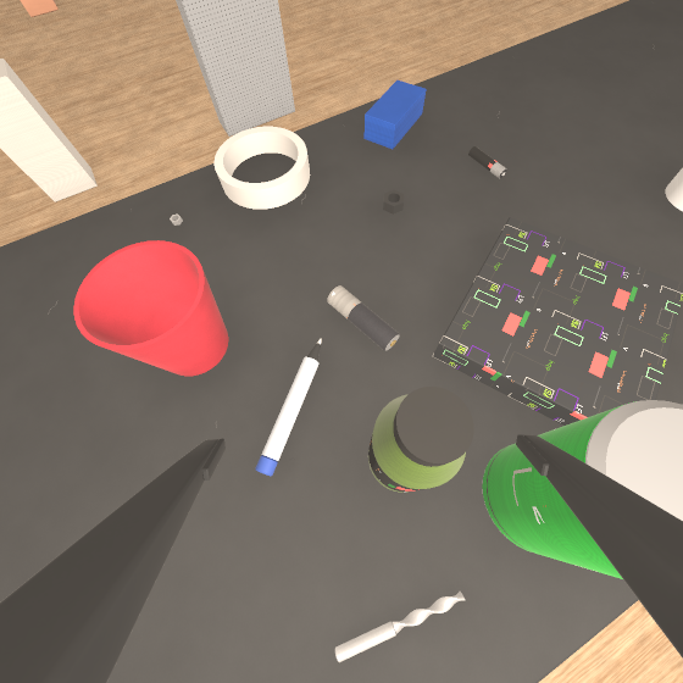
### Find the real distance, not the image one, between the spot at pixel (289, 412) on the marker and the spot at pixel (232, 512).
It's about 75 millimeters.

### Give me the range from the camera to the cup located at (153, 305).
About 264 millimeters.

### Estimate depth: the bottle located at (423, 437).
I'd say 132 millimeters.

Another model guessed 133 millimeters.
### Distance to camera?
That's 132 millimeters.

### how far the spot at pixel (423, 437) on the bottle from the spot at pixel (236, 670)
188 millimeters or so.

